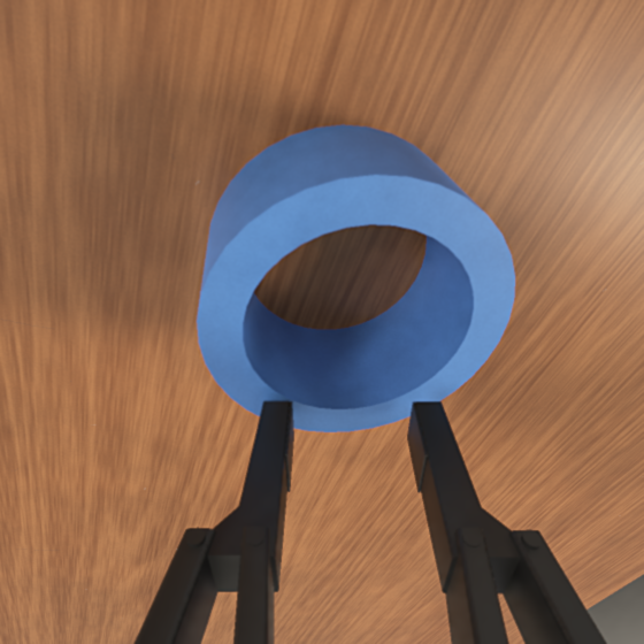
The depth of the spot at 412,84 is 144 mm.
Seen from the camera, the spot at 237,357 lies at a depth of 143 mm.
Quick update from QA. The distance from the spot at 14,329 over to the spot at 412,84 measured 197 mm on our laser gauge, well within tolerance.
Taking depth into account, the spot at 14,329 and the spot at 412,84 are 197 mm apart.
